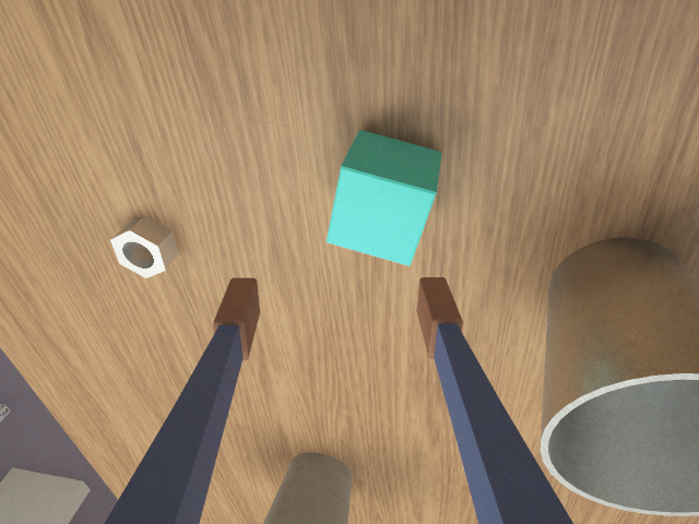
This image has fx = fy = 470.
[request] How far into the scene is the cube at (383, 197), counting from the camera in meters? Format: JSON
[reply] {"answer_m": 0.199}
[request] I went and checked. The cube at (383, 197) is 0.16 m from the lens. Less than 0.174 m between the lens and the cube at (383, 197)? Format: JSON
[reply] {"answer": true}
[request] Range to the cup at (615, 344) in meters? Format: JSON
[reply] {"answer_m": 0.139}
